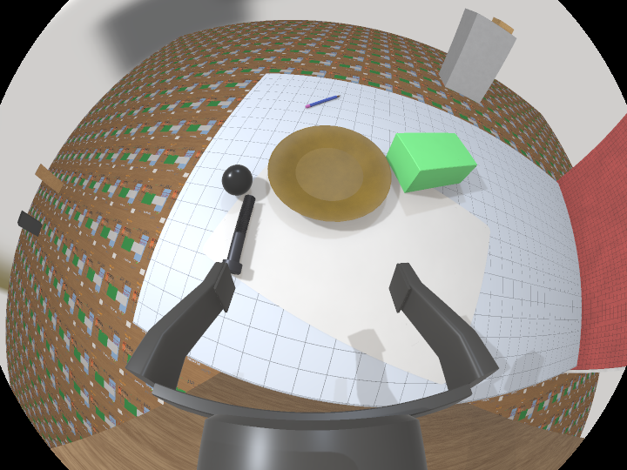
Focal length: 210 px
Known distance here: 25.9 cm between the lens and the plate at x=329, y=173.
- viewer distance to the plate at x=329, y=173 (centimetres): 25.9
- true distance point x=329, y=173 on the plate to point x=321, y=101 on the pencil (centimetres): 16.7
